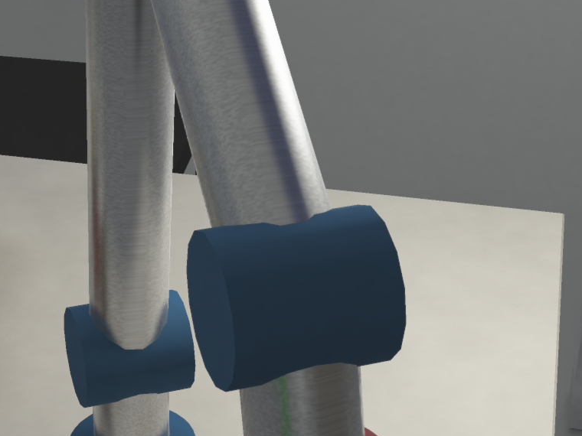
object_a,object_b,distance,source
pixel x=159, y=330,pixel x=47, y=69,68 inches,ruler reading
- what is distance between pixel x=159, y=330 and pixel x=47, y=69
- 68 inches
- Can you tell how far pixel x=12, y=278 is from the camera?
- Around 58.3 inches
